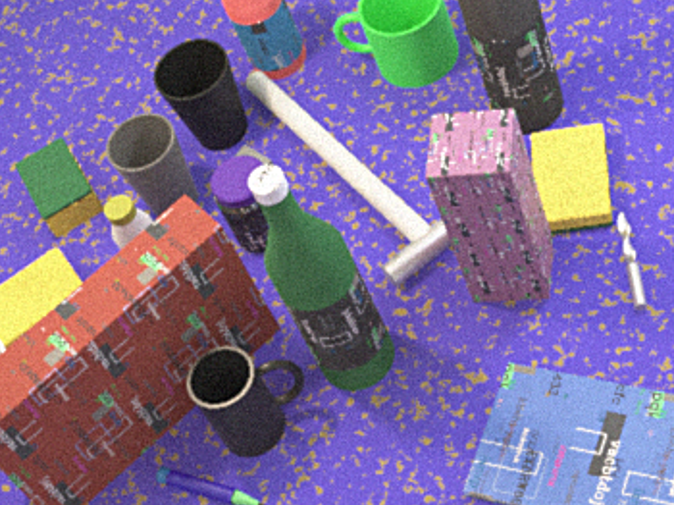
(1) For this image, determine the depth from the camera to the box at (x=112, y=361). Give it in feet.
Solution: About 5.1 feet
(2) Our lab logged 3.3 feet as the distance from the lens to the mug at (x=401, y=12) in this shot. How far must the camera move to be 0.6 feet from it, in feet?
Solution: 2.7 feet
